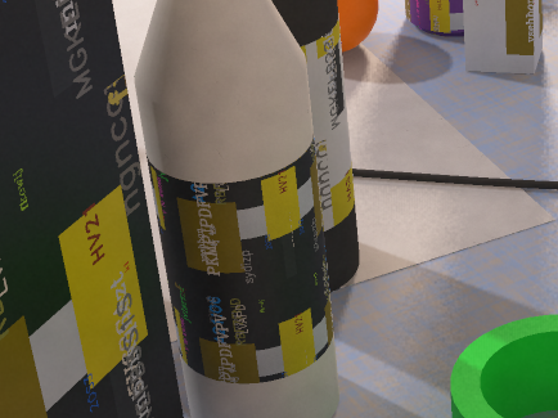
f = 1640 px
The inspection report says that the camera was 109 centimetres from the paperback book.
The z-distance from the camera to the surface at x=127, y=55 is 117 centimetres.
